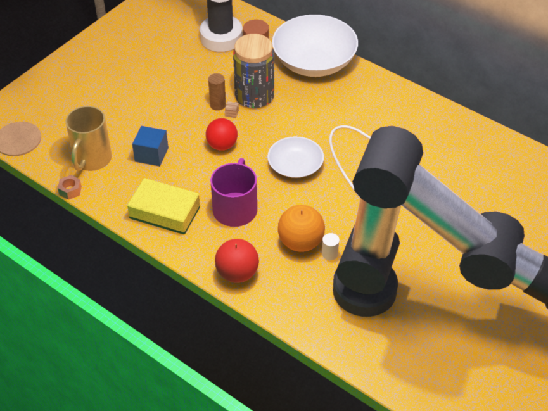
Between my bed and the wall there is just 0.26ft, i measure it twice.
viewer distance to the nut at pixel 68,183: 6.1ft
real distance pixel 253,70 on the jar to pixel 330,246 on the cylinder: 1.3ft
